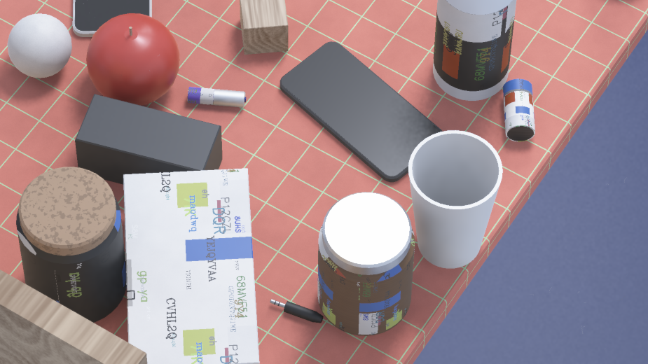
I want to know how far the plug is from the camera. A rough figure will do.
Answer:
2.3 meters
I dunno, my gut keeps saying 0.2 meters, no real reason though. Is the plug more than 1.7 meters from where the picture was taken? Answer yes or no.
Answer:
yes
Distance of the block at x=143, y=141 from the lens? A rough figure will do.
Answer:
2.4 meters
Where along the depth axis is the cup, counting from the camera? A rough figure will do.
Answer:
2.3 meters
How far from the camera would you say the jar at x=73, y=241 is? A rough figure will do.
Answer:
2.2 meters
